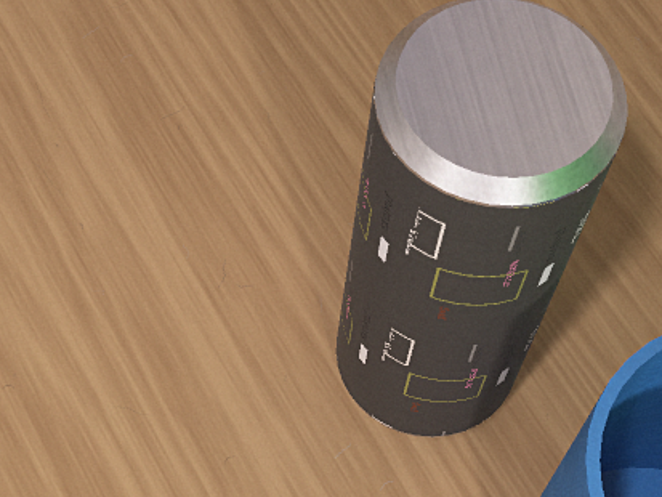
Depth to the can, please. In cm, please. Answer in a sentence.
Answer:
I'd estimate 28.1cm.
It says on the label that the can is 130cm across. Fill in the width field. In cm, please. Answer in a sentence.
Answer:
That 130cm doesn't fit this picture. I'd estimate 5.1cm.
